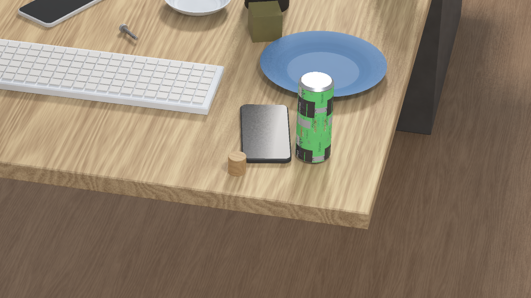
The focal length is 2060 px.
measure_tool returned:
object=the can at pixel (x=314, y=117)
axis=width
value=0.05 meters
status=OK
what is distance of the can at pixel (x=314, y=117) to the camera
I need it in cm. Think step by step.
Real span = 5.0 cm, as given
Endpoints: (297, 116), (332, 118)
Apparent span = sqrt((332 - 297)**2 + (118 - 116)**2) = 35 px
Distance = focal length * real span / apparent span = 2060 * 5.0 / 35 = 294.3 cm
